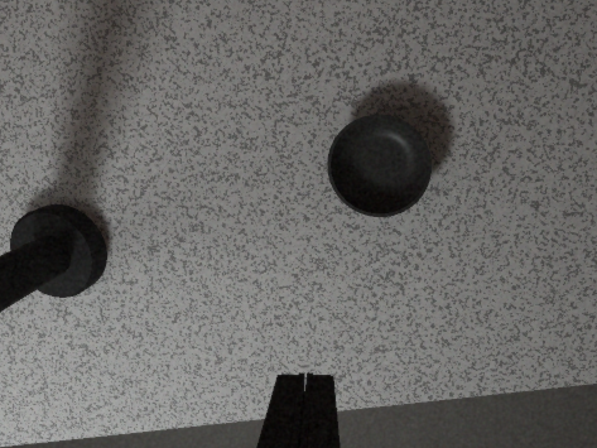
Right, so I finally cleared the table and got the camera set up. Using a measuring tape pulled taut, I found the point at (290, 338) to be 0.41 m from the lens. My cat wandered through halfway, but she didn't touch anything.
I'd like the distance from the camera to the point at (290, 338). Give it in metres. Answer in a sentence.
That's given as 0.41 m.

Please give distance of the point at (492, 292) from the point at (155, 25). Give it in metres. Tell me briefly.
Straight line: 0.295 m.

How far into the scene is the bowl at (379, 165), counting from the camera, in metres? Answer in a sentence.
The depth is 0.35 m.

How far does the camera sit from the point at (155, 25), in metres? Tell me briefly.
0.361 m from the camera.

